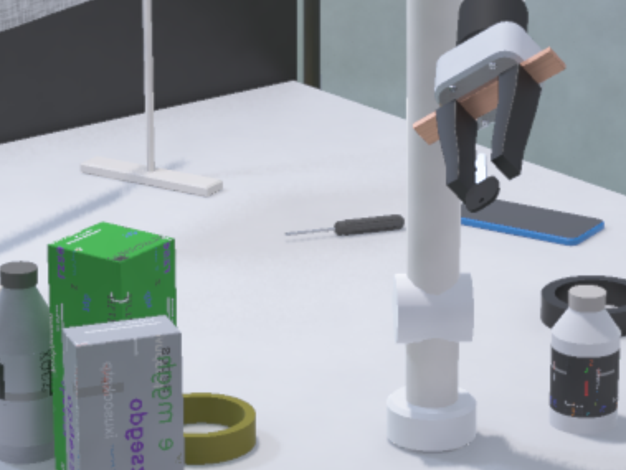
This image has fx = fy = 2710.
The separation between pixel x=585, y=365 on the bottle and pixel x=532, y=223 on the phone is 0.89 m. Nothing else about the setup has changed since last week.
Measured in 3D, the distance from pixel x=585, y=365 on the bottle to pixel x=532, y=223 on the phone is 0.89 m.
